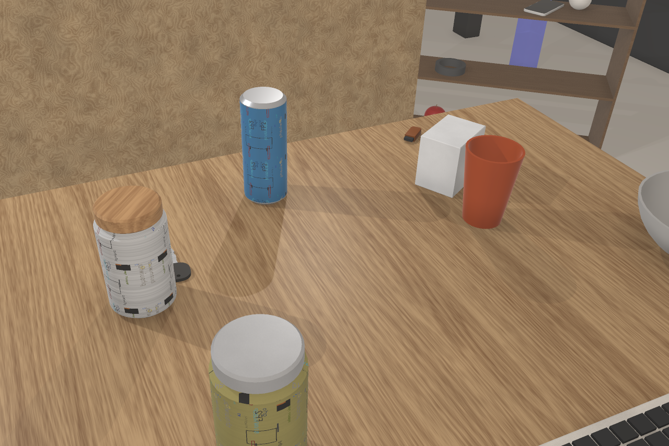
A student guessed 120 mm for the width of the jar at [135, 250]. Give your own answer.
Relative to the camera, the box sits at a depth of 809 mm.
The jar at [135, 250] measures 62 mm across.
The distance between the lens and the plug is 952 mm.
